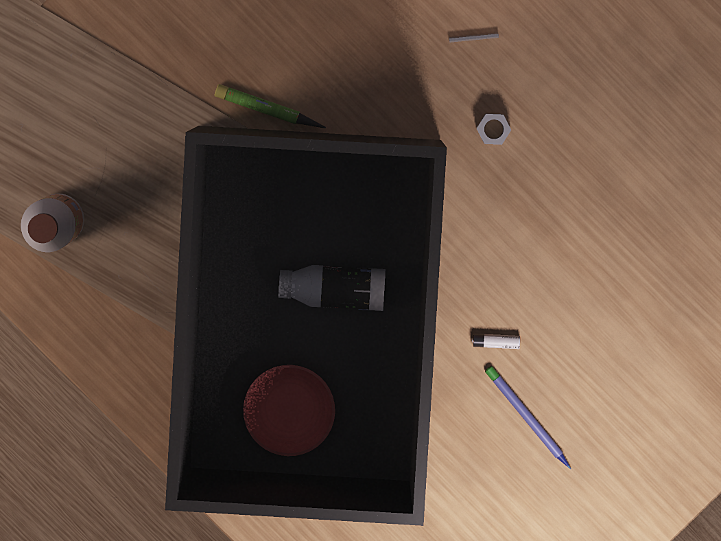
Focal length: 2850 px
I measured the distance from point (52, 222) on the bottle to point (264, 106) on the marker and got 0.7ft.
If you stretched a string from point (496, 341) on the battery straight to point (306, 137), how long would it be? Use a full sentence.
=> As the crow flies, point (496, 341) on the battery to point (306, 137) is 0.9ft.
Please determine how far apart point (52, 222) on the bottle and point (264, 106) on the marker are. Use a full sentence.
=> The straight-line distance between point (52, 222) on the bottle and point (264, 106) on the marker is 0.7ft.
